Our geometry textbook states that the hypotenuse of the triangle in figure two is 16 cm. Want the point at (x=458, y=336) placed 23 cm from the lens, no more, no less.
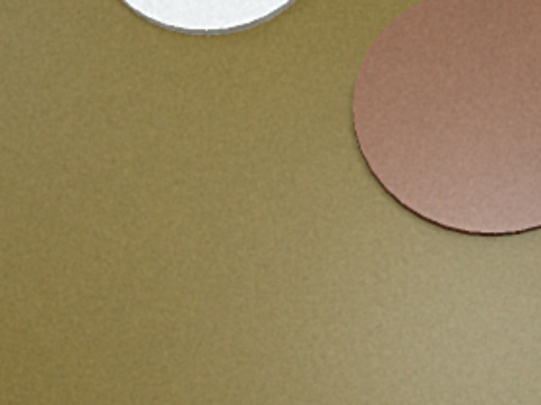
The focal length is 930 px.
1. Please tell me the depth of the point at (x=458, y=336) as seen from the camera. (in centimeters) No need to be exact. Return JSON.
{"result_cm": 30}
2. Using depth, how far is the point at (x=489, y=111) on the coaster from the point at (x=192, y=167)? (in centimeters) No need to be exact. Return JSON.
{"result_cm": 11}
